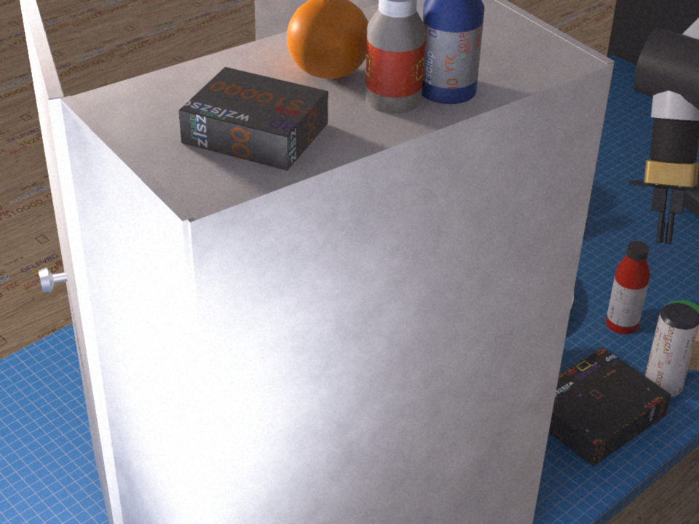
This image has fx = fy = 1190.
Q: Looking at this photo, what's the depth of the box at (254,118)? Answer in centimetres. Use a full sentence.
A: The camera sees the box at (254,118) at a depth of 90.5 cm.
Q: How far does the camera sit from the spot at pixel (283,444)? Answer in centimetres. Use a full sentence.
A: The spot at pixel (283,444) has a depth from the camera of 105.4 cm.
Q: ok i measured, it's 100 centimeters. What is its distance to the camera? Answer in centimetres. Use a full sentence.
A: Along the camera's viewing axis, the spot at pixel (283,444) is 100 cm out.
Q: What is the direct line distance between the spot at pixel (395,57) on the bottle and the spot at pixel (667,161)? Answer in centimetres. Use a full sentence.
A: The Euclidean distance from the spot at pixel (395,57) on the bottle to the spot at pixel (667,161) measures 85.1 cm.
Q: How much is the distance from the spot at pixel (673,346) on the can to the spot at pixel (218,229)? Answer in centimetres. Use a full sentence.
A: Taking depth into account, the spot at pixel (673,346) on the can and the spot at pixel (218,229) are 85.5 cm apart.
